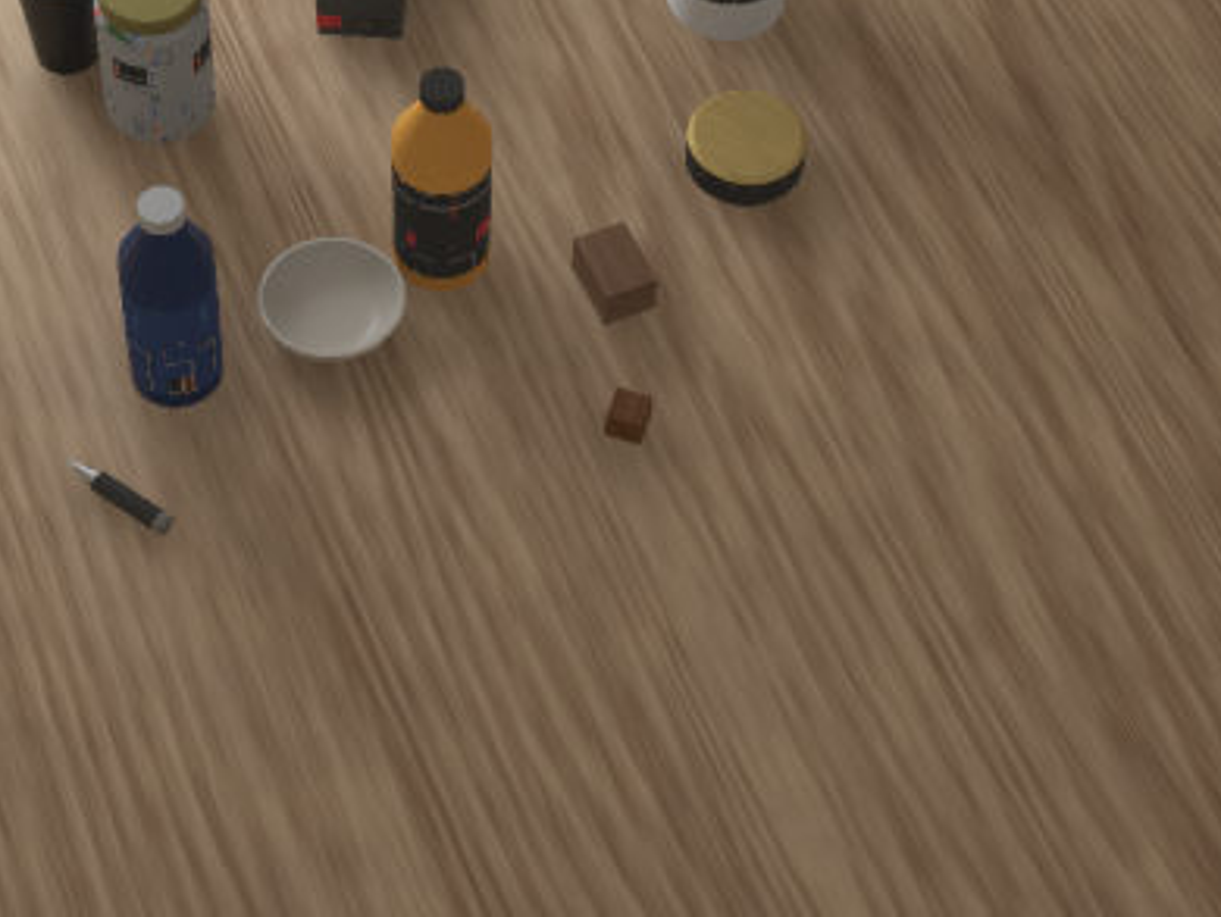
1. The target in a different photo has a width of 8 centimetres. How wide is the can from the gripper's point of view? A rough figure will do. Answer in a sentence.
I'd put it at 8 centimetres.
